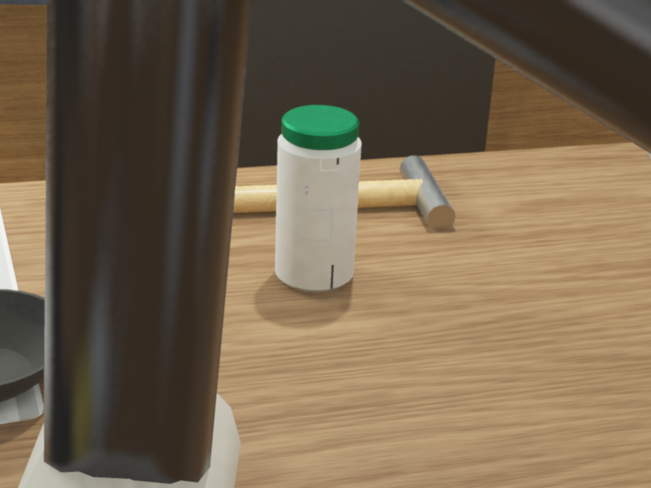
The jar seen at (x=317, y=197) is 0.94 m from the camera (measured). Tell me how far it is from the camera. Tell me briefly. 0.94 m from the camera.
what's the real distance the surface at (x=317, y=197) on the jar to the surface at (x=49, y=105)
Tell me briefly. It comes to 0.505 m.
